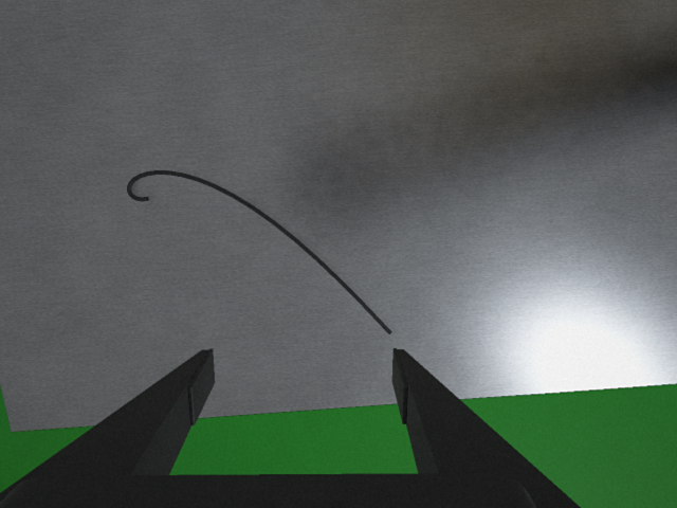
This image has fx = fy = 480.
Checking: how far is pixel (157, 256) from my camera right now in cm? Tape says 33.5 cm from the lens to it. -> 33.5 cm
